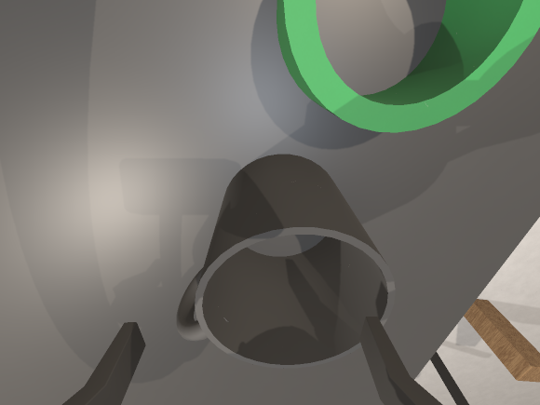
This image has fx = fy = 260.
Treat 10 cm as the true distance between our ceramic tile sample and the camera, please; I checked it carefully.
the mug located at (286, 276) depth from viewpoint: 18 cm.
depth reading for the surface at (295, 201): 11 cm.
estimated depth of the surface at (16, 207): 18 cm.
